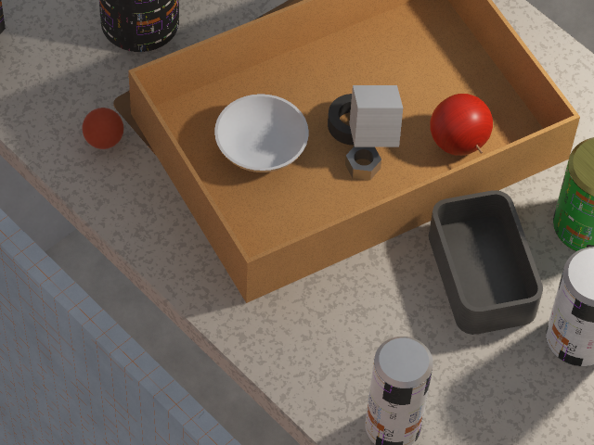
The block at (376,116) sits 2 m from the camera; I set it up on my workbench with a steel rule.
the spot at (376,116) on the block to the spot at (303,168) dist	0.1 m
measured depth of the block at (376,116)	2 m
